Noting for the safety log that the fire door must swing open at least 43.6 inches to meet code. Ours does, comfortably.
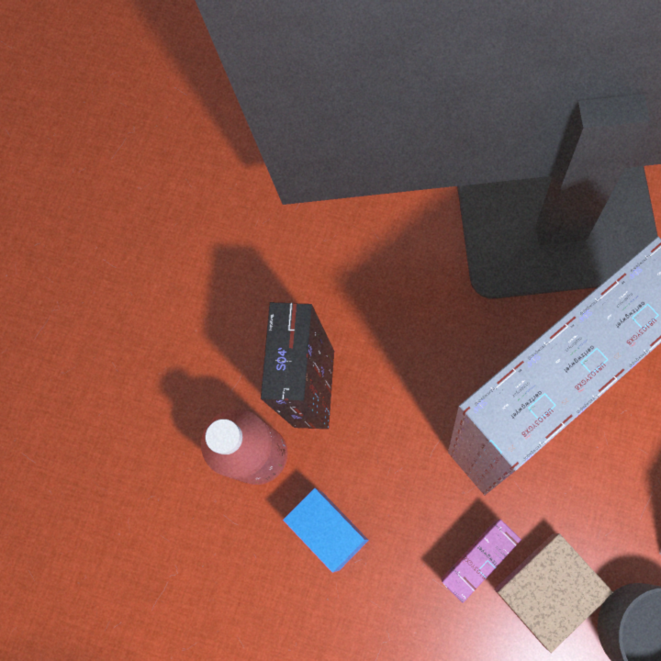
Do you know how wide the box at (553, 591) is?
3.3 inches
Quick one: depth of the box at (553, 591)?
31 inches
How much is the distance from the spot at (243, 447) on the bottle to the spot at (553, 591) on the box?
13 inches
